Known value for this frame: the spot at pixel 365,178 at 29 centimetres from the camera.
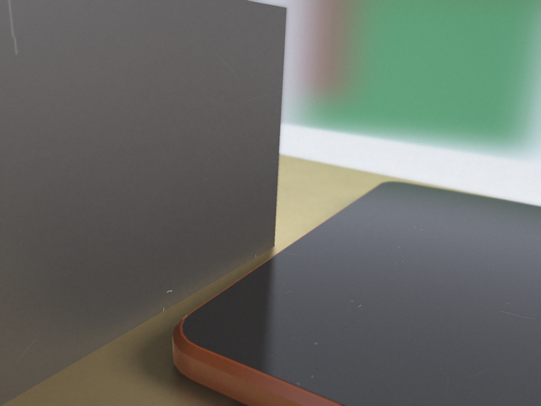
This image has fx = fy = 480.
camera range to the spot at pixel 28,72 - 9 centimetres
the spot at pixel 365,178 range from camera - 29 centimetres
